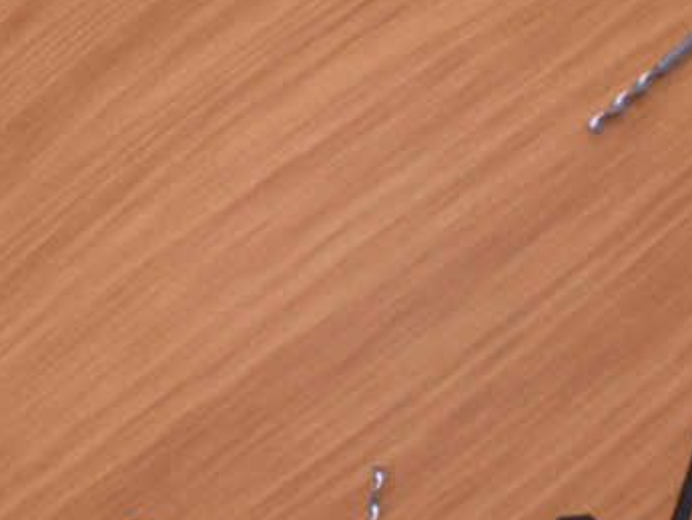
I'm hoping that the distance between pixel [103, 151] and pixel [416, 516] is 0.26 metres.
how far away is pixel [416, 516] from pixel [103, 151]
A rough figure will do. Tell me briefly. Approximately 0.15 metres.
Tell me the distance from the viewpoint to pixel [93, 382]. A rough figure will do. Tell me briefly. That's 0.18 metres.
